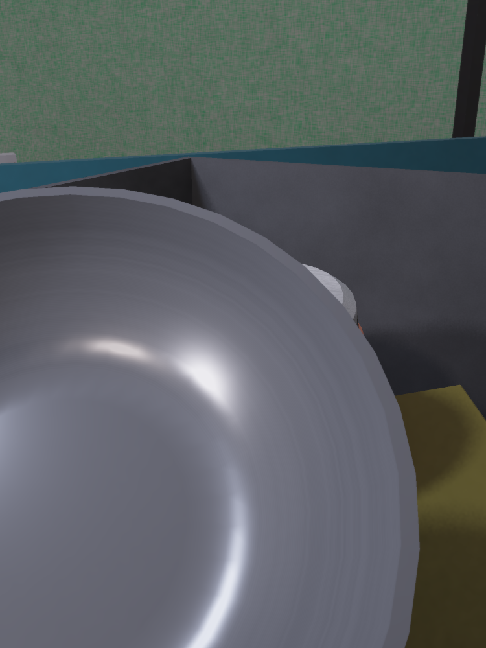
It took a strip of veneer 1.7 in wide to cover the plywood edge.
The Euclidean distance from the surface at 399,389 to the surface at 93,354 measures 10.3 in.
